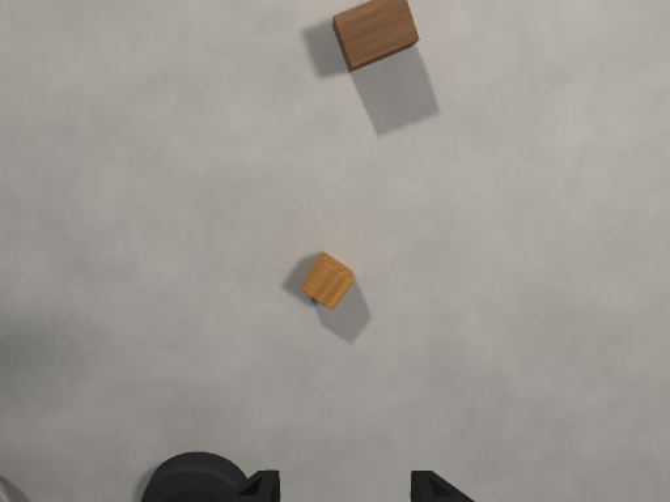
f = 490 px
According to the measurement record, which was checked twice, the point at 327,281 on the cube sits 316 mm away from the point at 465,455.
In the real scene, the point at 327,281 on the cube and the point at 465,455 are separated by 316 mm, point to point.
